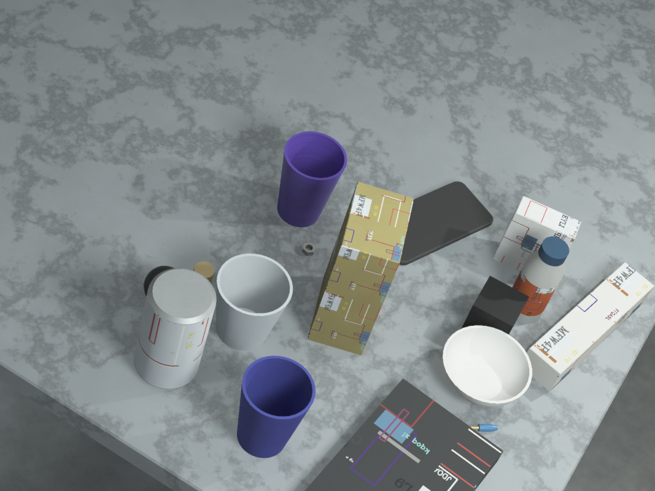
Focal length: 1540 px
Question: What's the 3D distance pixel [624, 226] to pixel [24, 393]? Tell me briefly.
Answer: approx 2.4 feet

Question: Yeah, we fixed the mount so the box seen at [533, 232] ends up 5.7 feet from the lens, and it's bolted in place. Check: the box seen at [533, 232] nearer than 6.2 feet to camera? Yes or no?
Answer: Yes

